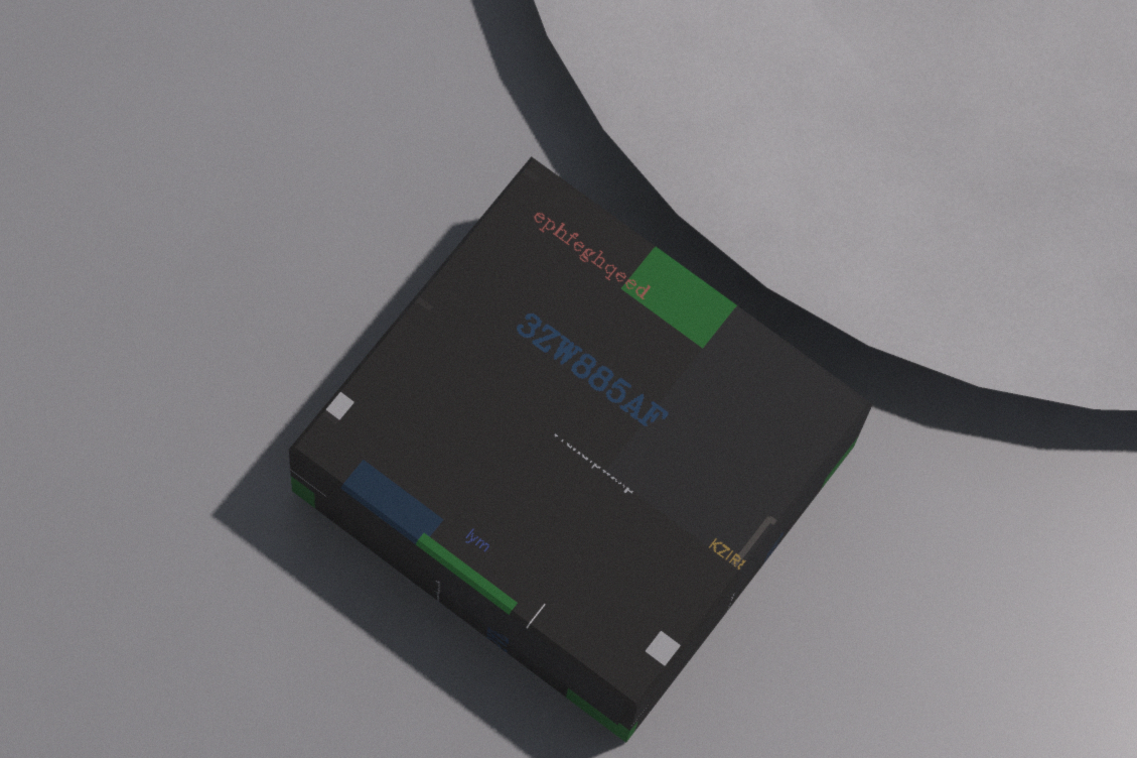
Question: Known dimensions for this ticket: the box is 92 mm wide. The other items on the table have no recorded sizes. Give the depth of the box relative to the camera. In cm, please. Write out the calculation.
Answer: True size = 9.2 cm (given)
Opposite edges: (403, 312), (753, 576)
Apparent size = sqrt((753 - 403)^2 + (576 - 312)^2) = 438 px
Focal length ≈ 3480 px
Distance from the camera = focal length * true size / apparent size = 3480 * 9.2 / 438 = 73.1 cm
